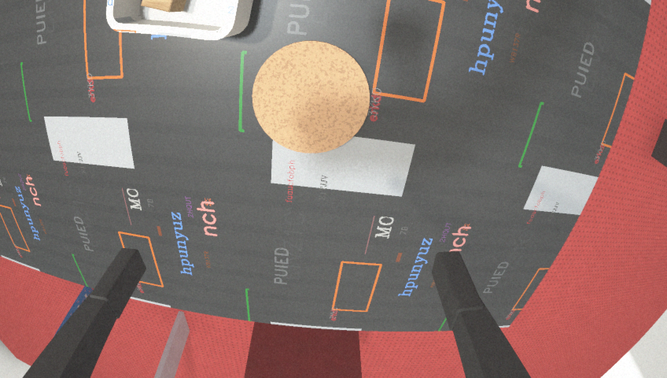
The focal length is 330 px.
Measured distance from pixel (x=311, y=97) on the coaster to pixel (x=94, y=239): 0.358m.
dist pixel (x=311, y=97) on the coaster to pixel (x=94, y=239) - 0.358m
